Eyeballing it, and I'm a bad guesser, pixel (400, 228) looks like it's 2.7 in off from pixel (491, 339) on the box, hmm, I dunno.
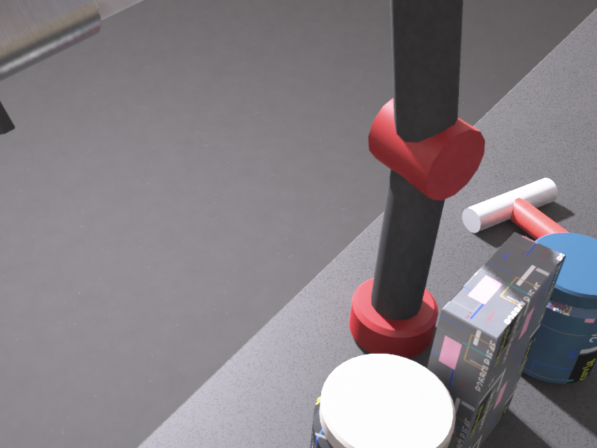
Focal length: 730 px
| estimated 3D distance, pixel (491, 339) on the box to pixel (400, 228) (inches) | 5.6 |
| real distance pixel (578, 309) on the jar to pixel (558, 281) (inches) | 1 |
